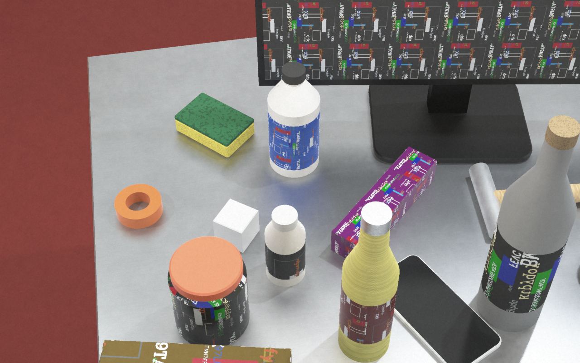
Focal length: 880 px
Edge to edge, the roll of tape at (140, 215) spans 60 millimeters.
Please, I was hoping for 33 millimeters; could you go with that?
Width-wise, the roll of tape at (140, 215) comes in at 60 millimeters.
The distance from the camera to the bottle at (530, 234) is 901 millimeters.
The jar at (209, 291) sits 942 millimeters from the camera.
